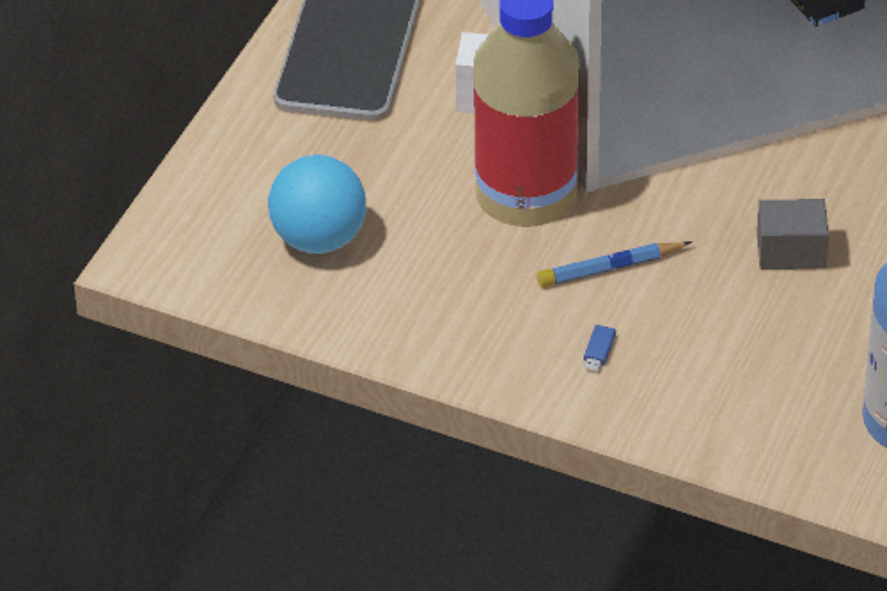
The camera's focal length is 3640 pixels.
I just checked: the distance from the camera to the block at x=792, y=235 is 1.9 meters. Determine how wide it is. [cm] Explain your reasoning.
Depth ≈ 190.0 cm (from the question)
Edges: (758, 234), (827, 234)
Size in the image = 827 − 758 = 69 px
Real size = depth × size in the image ÷ focal length = 190.0 × 69 ÷ 3640 = 3.6 cm
